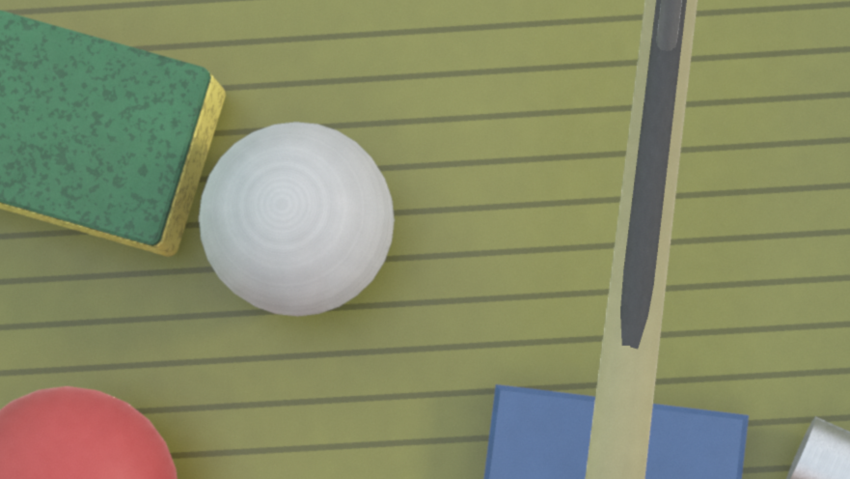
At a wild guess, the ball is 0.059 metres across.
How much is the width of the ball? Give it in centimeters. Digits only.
6.5

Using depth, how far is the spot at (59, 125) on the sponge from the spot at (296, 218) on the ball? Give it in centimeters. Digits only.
10.1

